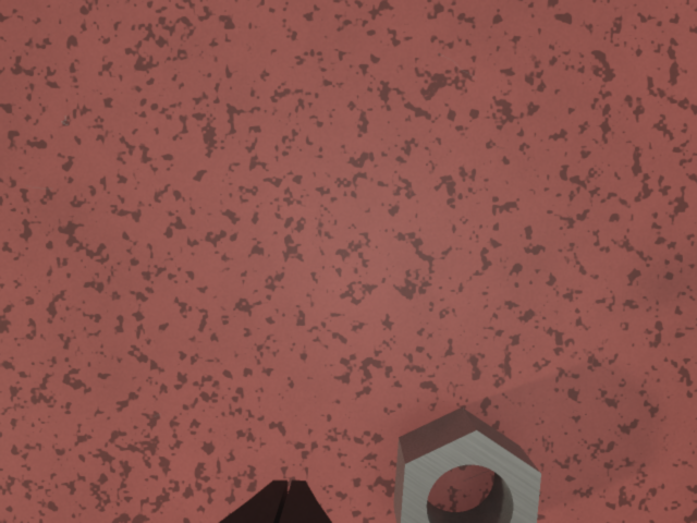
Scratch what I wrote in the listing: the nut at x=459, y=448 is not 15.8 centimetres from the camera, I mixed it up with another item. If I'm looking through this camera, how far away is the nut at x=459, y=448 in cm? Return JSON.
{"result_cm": 13}
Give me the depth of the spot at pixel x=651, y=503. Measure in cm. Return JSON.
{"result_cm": 14.9}
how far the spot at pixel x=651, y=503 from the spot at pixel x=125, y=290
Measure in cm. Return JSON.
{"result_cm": 15}
